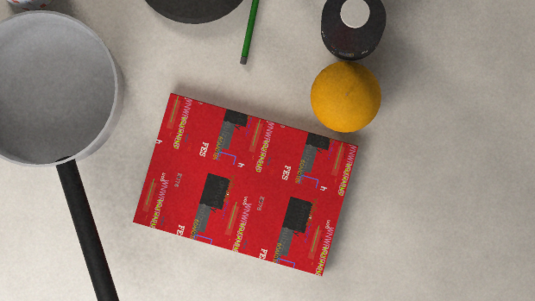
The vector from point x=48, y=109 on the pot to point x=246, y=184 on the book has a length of 0.24 m.
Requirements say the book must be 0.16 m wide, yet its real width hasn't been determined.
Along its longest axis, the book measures 0.22 m.
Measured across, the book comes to 0.15 m.
